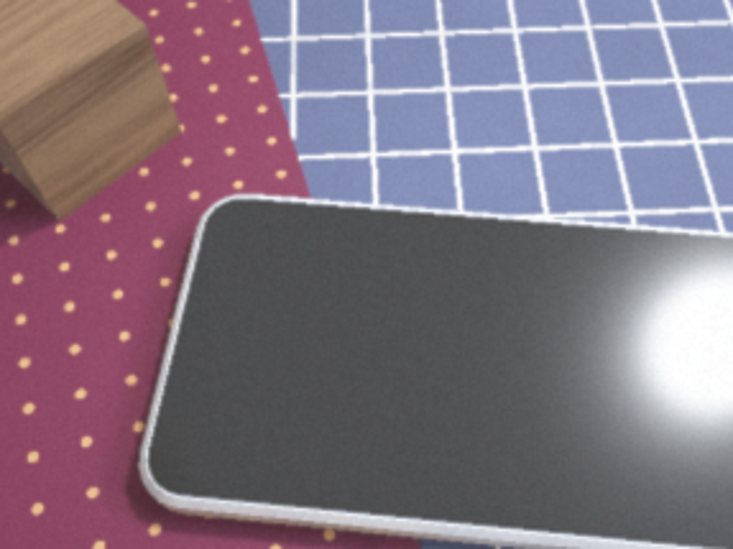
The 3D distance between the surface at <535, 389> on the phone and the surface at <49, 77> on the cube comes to 0.126 meters.
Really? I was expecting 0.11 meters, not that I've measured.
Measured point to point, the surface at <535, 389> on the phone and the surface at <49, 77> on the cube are 0.126 meters apart.
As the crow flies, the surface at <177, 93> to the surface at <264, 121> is 0.027 meters.
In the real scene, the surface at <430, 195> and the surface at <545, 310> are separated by 0.045 meters, point to point.
